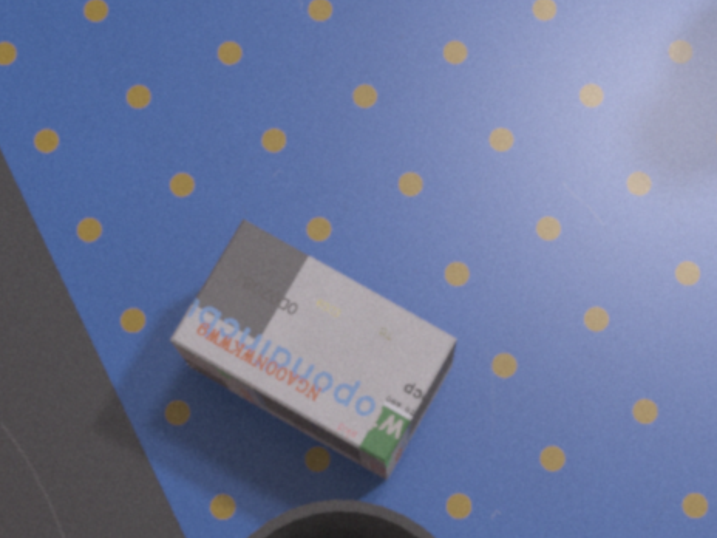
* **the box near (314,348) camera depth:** 57.7 centimetres
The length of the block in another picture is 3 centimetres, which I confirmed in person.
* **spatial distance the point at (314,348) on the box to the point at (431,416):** 6.6 centimetres
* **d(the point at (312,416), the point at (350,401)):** 1.1 centimetres
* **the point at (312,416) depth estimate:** 57.3 centimetres
